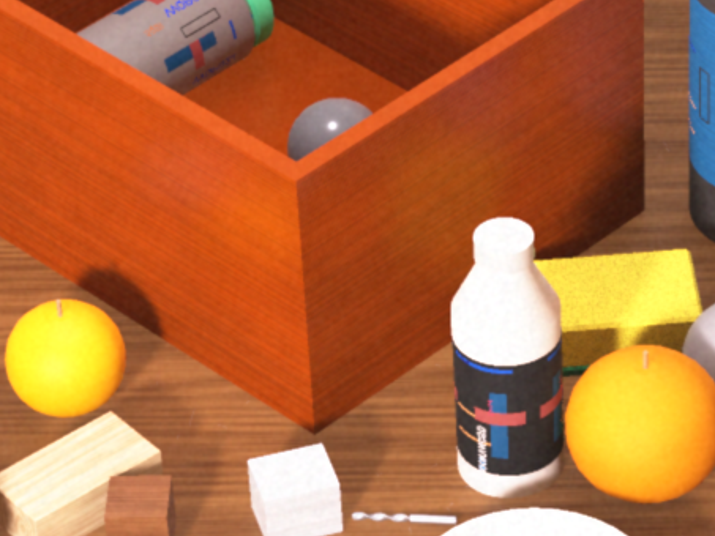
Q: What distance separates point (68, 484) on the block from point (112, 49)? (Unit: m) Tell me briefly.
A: 0.34 m or so.
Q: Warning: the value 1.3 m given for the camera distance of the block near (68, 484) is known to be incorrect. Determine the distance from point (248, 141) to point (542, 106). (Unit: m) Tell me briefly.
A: Estimated: 0.18 m.
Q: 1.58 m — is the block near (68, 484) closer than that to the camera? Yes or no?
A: no
